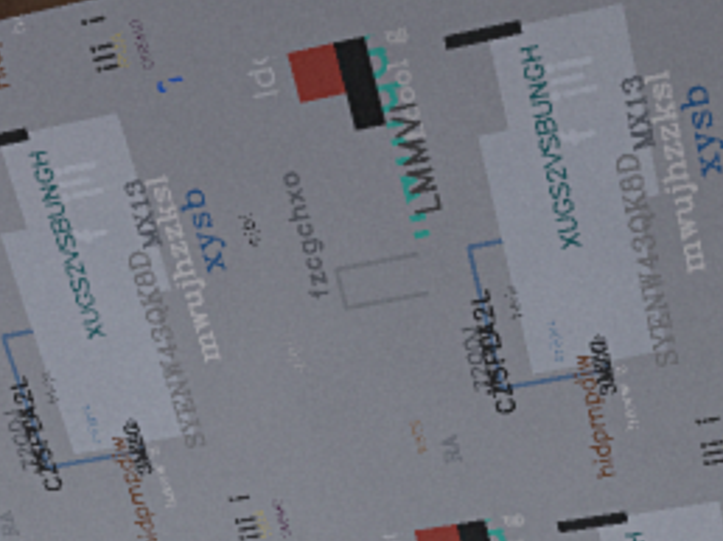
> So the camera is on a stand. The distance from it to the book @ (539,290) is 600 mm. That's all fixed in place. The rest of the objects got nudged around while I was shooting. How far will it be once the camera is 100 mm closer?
That comes to 500 mm.
